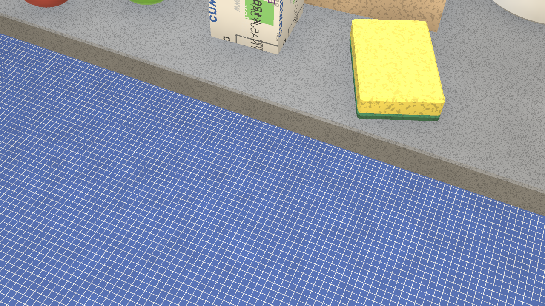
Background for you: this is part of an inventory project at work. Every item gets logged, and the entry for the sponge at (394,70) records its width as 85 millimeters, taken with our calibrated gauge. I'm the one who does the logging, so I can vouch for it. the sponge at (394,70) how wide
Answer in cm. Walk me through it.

Real size ≈ 8.5 cm (as stated)
No estimate is needed, so the answer is 8.5 cm.
